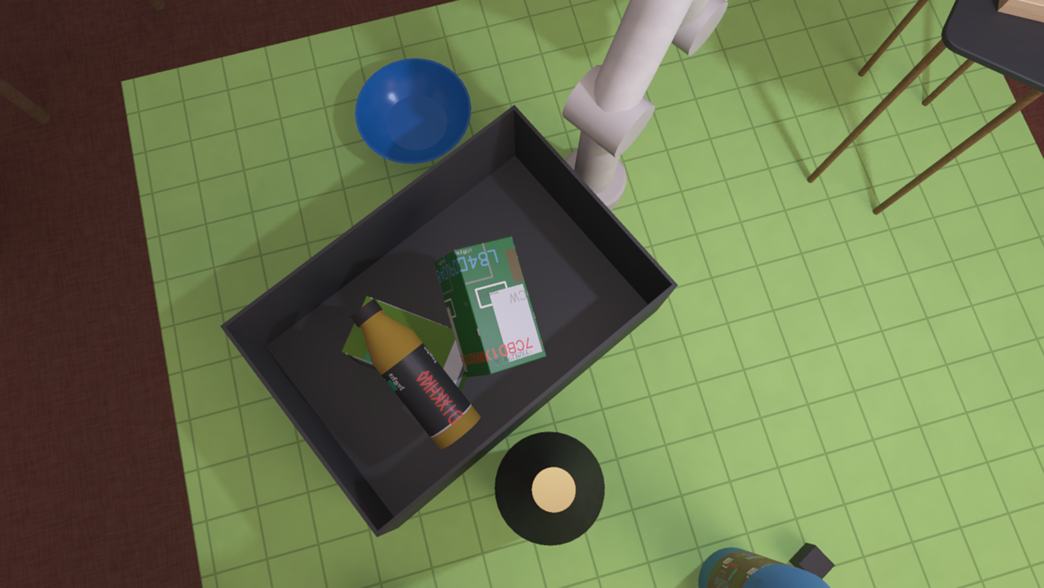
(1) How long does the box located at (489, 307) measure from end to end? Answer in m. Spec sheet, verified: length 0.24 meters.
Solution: 0.24
